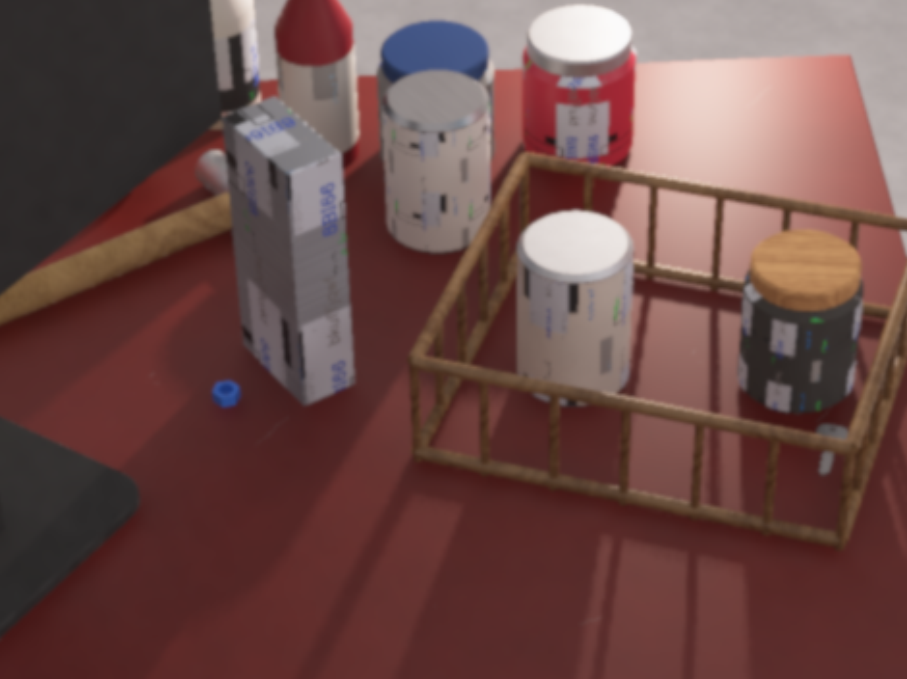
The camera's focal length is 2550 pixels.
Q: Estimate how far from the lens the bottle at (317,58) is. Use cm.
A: 181 cm, roughly.
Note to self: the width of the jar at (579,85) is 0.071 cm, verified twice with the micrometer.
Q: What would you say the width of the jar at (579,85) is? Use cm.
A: That 0.071 cm doesn't fit this picture. I'd estimate 8 cm.
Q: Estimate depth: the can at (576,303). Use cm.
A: 161 cm.
